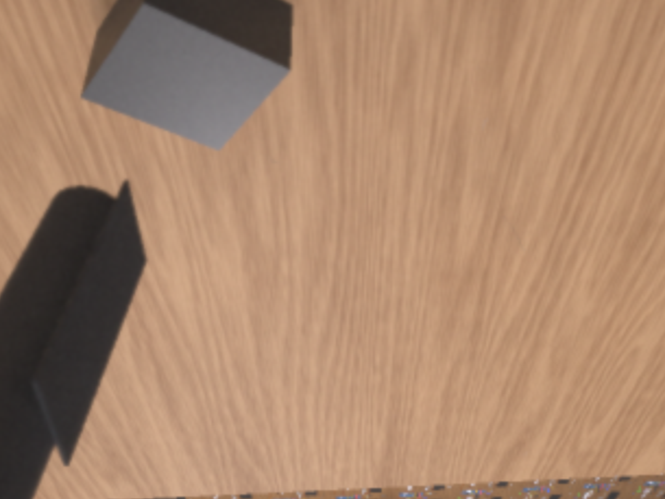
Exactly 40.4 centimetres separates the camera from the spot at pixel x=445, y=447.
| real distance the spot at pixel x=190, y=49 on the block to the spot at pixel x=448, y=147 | 8.2 centimetres |
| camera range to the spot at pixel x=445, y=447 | 40.4 centimetres |
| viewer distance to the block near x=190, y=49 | 16.7 centimetres |
